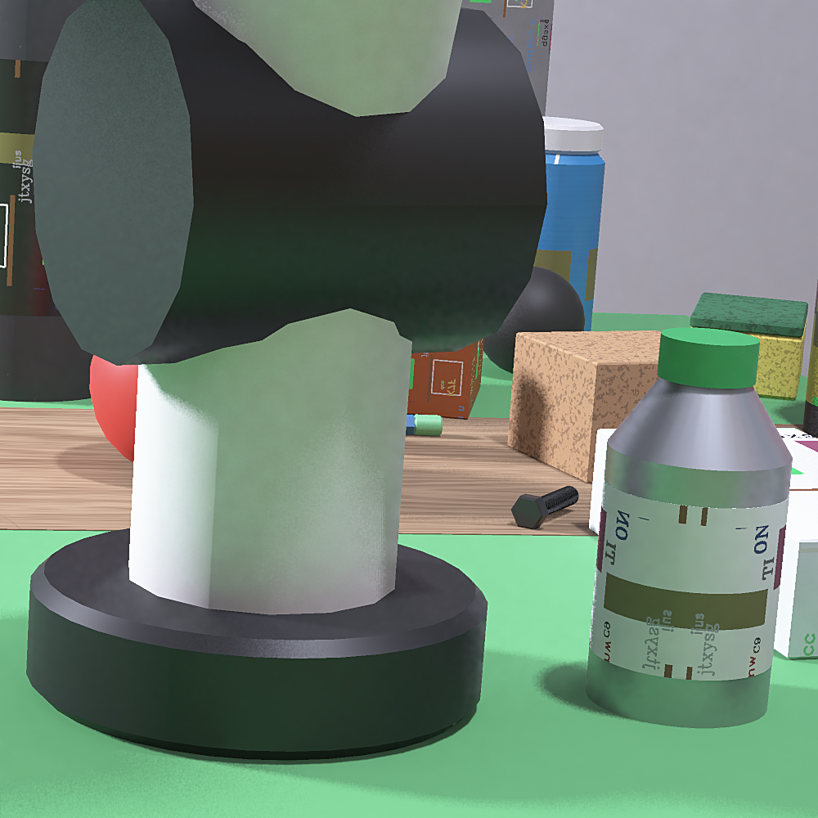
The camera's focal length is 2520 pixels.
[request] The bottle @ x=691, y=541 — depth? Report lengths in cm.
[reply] 74.7cm.
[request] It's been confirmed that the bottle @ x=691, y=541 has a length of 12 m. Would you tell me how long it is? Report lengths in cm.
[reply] 12 m can't be right. It looks like about 12cm.
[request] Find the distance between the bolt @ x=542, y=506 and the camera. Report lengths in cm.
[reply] 98.2cm.
